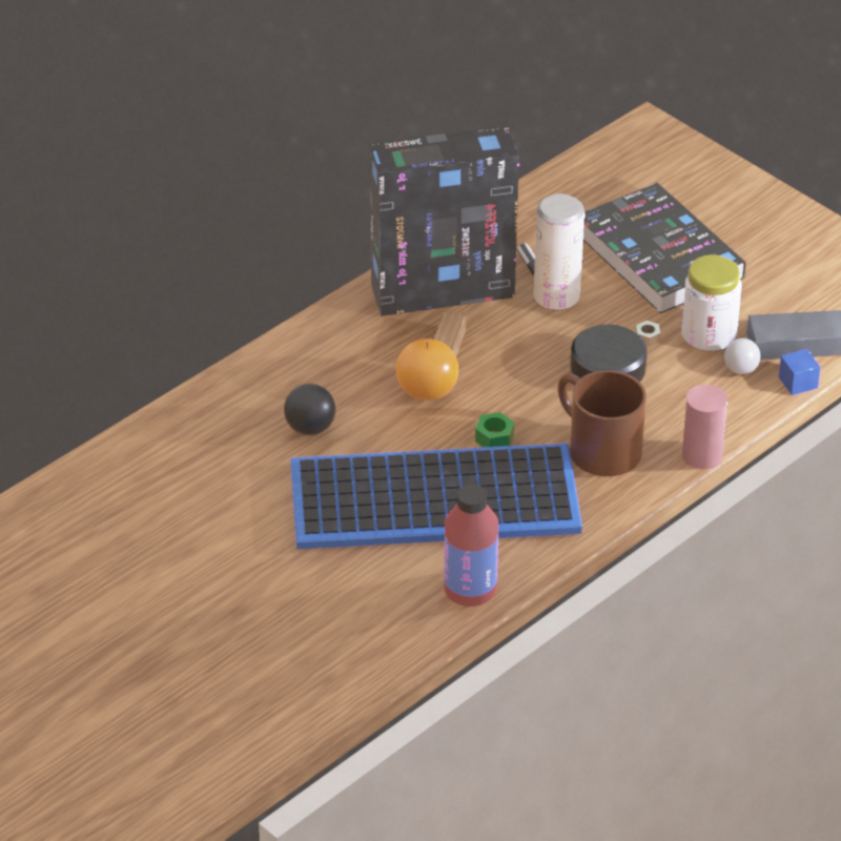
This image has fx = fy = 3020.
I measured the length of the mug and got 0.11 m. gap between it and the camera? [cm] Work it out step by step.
Real size: about 11.0 cm, as given
Endpoints: (599, 372), (610, 475)
Apparent size = sqrt((610 - 599)^2 + (475 - 372)^2) = 104 px
Depth = focal length * real size / apparent size = 3020 * 11.0 / 104 = 319.4 cm
